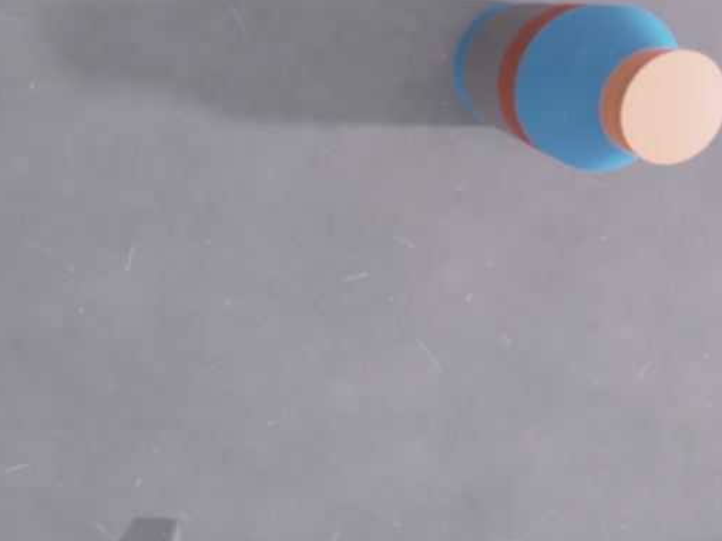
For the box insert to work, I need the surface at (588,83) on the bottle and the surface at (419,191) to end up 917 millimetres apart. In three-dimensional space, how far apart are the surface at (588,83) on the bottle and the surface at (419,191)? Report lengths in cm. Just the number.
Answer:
12.7
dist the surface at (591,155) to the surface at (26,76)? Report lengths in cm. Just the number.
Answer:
21.8
